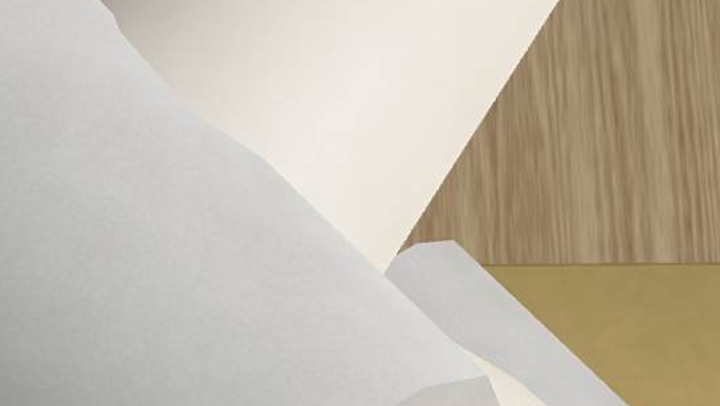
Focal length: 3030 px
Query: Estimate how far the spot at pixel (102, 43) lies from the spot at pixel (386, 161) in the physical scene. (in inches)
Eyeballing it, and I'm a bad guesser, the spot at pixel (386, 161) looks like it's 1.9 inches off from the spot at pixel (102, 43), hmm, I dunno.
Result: 2.1 inches.
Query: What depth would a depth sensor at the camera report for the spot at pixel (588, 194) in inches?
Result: 66.9 inches.
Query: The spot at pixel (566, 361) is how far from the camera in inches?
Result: 29.7 inches.
